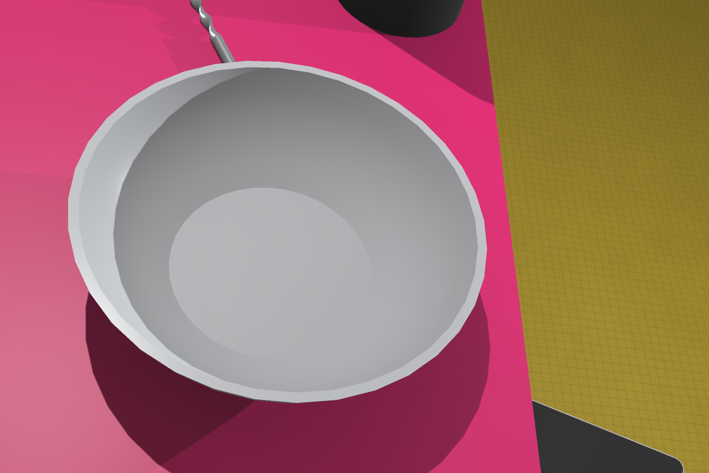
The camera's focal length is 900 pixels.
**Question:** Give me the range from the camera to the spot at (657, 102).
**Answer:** about 39.9 inches

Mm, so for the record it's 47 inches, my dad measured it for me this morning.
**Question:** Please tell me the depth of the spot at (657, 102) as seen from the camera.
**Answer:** 47 inches

